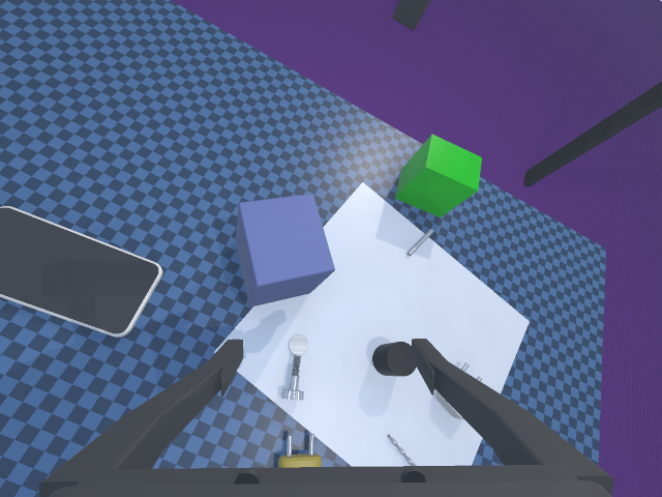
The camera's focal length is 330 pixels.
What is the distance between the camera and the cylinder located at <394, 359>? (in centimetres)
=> Approximately 30.3 centimeters.
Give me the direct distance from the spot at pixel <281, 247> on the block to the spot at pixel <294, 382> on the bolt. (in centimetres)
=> Approximately 12.5 centimeters.
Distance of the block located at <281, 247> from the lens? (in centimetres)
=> Approximately 25 centimeters.
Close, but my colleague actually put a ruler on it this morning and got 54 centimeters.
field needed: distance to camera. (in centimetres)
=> 54 centimeters.
